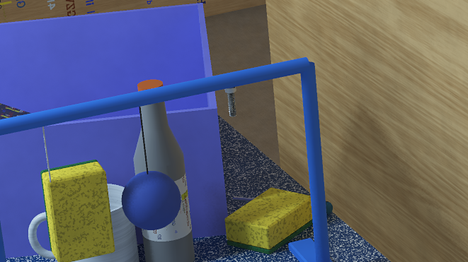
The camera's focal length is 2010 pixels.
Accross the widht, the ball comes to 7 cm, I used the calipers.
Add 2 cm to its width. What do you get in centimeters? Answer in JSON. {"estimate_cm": 9}
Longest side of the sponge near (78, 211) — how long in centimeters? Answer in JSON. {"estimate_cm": 12}
